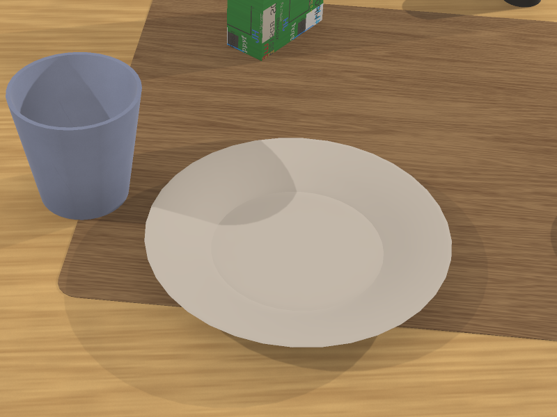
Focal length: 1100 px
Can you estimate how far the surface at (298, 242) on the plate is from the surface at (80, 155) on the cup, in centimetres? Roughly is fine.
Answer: Around 16 centimeters
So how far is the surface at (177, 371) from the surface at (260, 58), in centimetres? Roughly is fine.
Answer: Around 34 centimeters
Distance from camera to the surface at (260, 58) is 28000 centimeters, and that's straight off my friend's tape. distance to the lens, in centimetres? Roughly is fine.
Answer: 28000 centimeters can't be right. It looks like about 93 centimeters.
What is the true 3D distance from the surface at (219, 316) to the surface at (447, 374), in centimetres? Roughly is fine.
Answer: Around 15 centimeters
